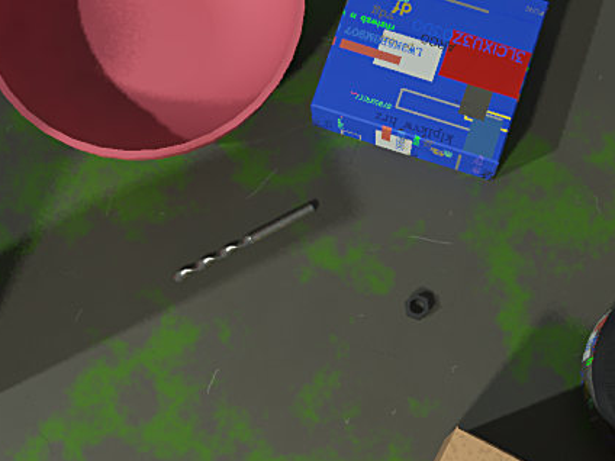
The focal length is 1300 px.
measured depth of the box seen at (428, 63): 21.8 inches.
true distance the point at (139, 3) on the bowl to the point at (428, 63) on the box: 5.3 inches.
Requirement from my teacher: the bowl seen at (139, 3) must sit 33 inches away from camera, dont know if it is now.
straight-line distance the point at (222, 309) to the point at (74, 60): 5.1 inches.
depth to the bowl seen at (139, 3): 23.3 inches.
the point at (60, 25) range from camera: 23.1 inches.
